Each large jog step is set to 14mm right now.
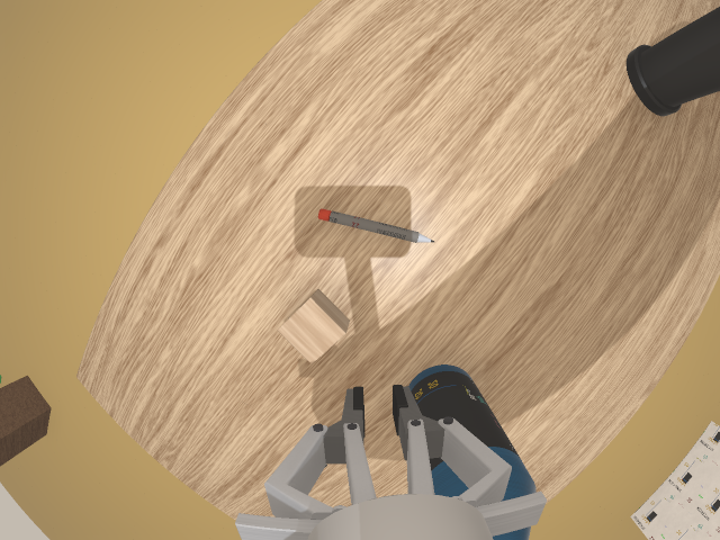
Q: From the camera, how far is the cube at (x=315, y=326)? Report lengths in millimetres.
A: 253mm
